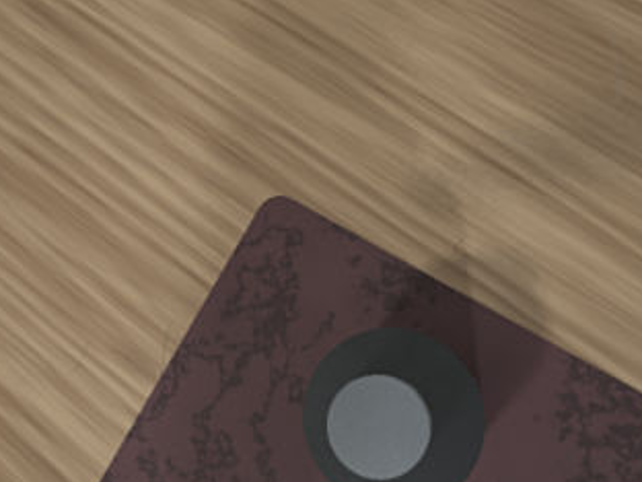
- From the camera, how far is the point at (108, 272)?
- ~40.9 cm
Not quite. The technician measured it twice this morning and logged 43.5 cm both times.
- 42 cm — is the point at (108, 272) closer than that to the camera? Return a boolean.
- false
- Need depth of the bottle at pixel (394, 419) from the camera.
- ~24.9 cm
